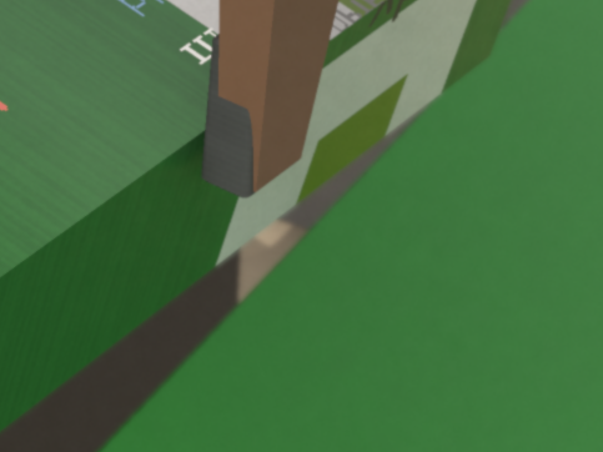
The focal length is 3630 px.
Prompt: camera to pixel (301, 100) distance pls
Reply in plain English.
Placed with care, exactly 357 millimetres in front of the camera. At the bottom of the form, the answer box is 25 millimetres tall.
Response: That's 357 millimetres.

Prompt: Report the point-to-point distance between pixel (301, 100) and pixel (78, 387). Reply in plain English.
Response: I get 555 millimetres.

